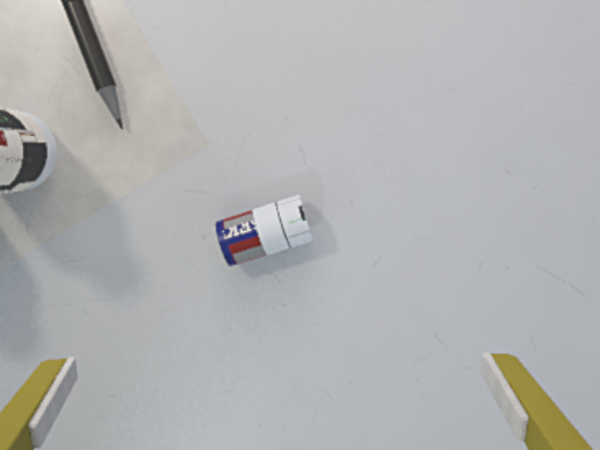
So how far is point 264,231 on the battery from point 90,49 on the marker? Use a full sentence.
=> From point 264,231 on the battery to point 90,49 on the marker it is 17 centimeters.
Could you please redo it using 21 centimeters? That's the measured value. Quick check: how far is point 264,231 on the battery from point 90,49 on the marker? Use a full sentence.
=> In the real scene, point 264,231 on the battery and point 90,49 on the marker are separated by 21 centimeters, point to point.
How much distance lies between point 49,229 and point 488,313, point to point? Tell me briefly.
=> Straight-line distance, point 49,229 to point 488,313: 40 centimeters.
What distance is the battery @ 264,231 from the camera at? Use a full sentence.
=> The depth of the battery @ 264,231 is 46 centimeters.
